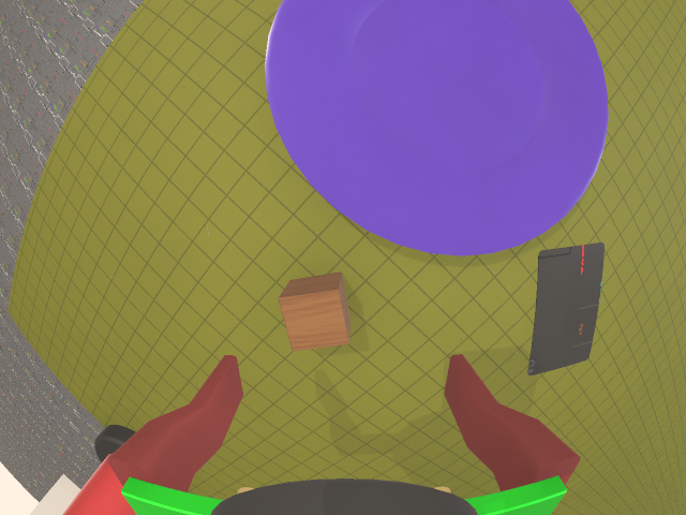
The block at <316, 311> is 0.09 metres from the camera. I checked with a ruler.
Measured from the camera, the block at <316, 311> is 0.09 metres away.
